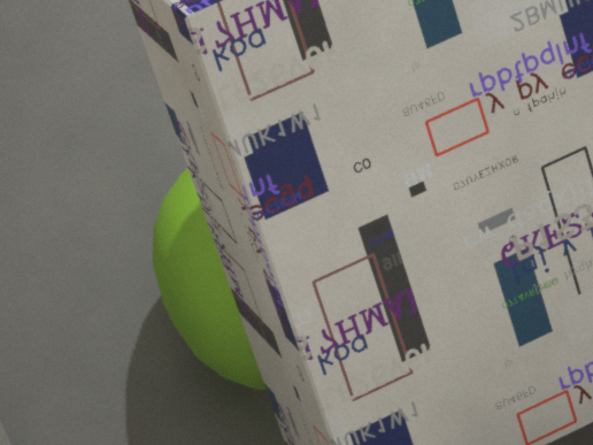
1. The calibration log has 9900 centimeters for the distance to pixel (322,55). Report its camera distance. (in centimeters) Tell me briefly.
I think there's been a mix-up: it looks like 80 centimeters, not 9900 centimeters.
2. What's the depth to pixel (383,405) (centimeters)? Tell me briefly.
Somewhere near 84.1 centimeters.
